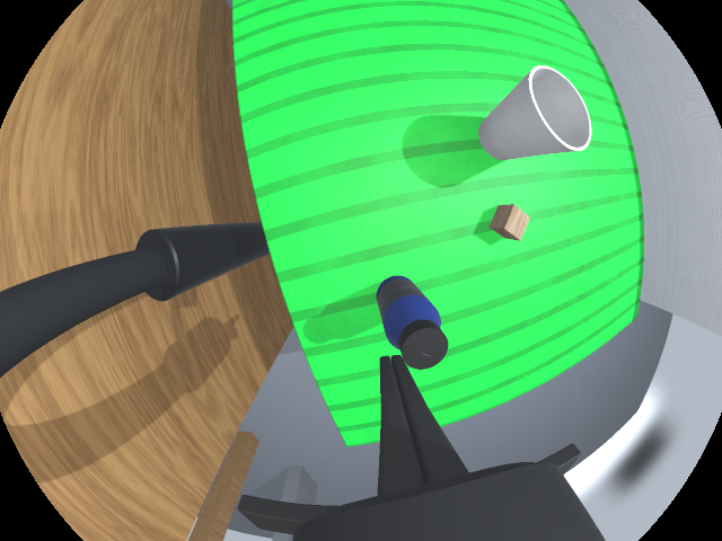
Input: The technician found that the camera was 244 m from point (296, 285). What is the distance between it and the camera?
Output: About 244 mm, going by the photo. Is 244 m a typo?
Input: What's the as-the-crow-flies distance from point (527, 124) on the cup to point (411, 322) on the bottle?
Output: Around 175 mm, point to point.
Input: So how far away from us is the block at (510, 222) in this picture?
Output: 203 mm.
